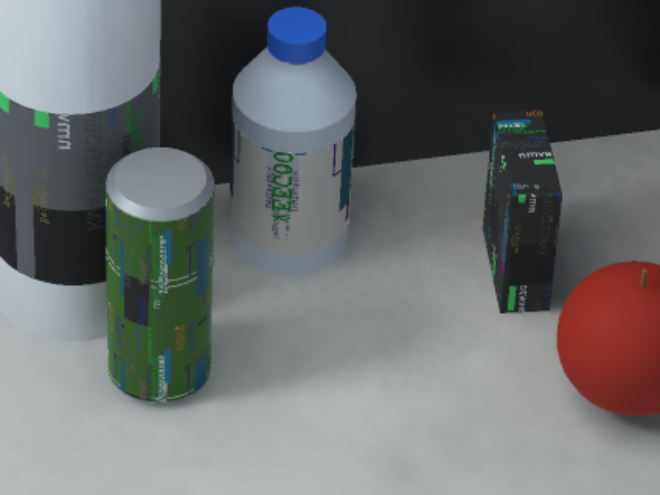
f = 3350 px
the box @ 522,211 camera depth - 1.72 m
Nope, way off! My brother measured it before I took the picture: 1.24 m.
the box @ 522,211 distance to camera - 1.24 m
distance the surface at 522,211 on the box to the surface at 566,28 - 0.1 m
